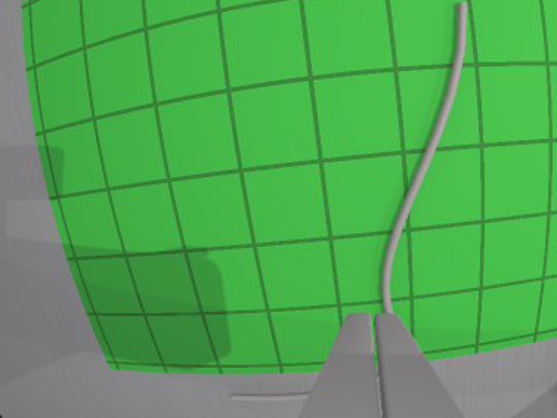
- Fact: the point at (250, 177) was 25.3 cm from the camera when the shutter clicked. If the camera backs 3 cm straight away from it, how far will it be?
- 28.3 cm
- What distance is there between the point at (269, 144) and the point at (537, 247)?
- 19.8 cm
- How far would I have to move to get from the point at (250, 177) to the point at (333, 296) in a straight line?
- 9.9 cm
